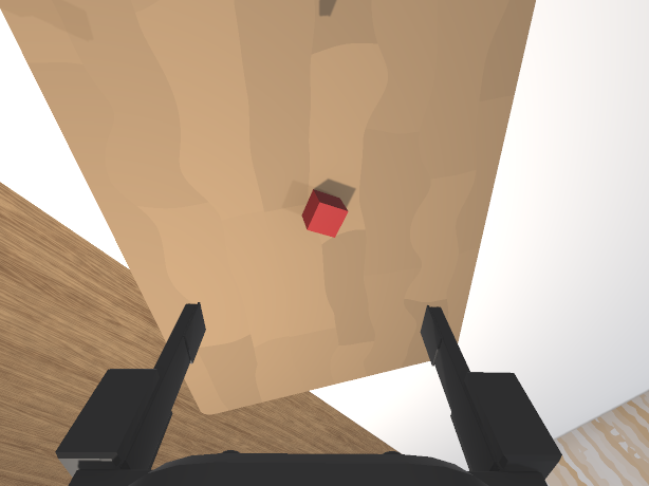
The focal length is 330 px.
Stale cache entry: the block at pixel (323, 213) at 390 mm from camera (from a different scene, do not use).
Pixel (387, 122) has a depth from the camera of 323 mm.
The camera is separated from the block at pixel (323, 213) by 325 mm.
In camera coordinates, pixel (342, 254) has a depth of 397 mm.
